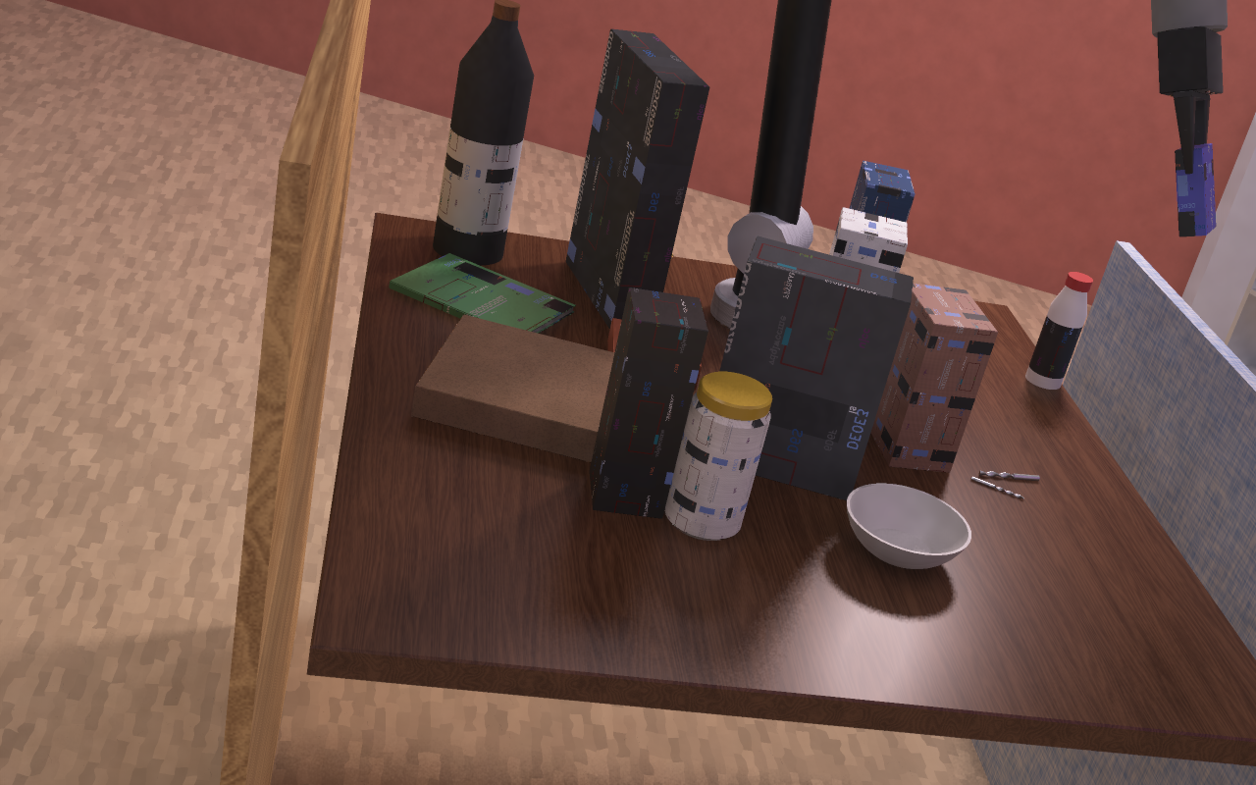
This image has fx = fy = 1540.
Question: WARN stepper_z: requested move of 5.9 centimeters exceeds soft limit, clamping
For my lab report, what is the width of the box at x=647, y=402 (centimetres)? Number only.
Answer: 8

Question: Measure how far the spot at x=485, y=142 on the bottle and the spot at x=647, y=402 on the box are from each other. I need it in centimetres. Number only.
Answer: 54

